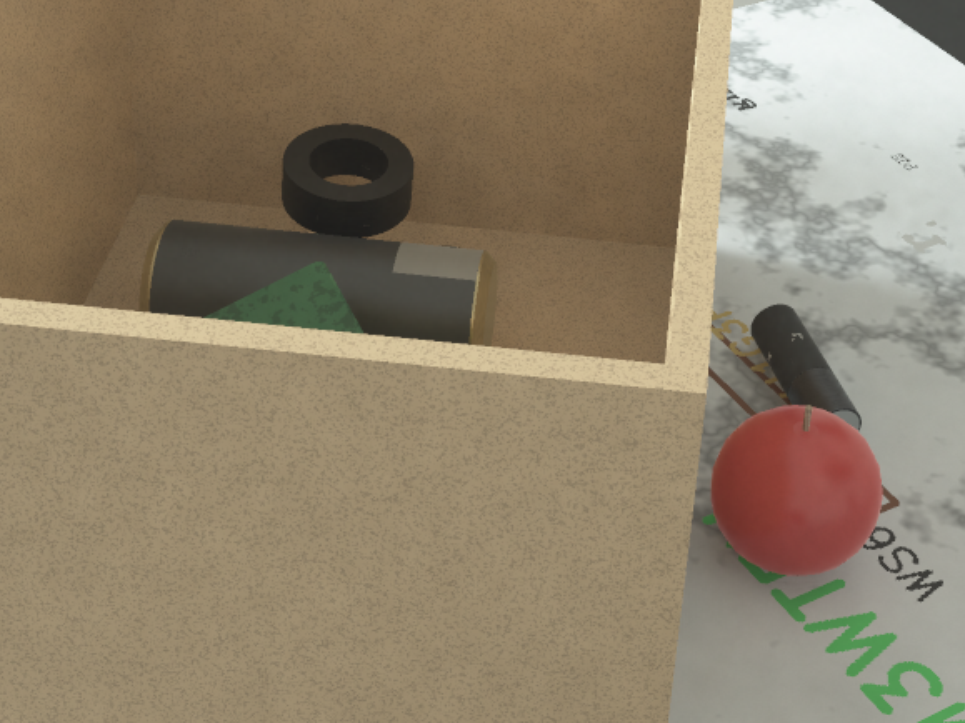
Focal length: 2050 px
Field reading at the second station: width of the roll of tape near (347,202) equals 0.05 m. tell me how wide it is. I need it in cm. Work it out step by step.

True span ~ 5.0 cm, as given
So the width is 5.0 cm.
